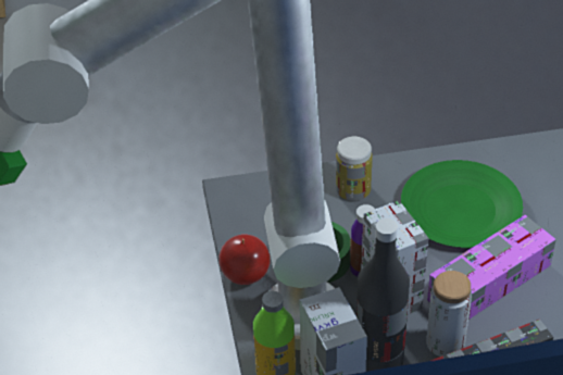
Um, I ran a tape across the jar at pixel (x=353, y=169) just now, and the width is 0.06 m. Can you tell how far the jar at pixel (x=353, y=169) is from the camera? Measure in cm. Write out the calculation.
Physical size = 6.0 cm (from the question)
Edges: (336, 169), (371, 169)
Size in the image = 371 − 336 = 35 px
Focal length ≈ 1260 px
Depth = focal length × physical size / size in the image = 1260 × 6.0 / 35 = 216.0 cm
